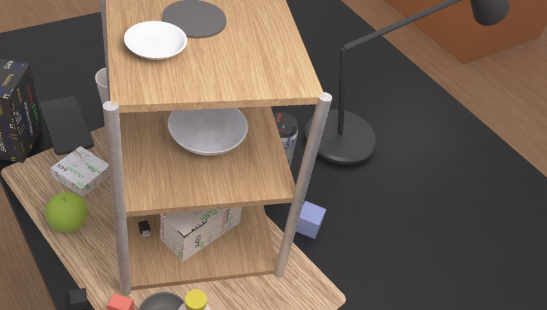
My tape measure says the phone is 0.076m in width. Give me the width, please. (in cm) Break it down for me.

Actual size ~ 7.6 cm (as stated)
So the width is 7.6 cm.
